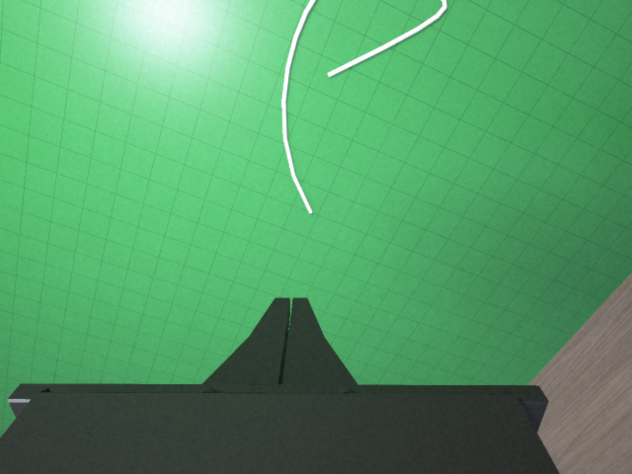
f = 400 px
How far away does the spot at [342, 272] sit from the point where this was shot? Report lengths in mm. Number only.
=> 429
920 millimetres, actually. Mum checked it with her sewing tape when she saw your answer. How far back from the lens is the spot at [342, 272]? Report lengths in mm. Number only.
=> 920
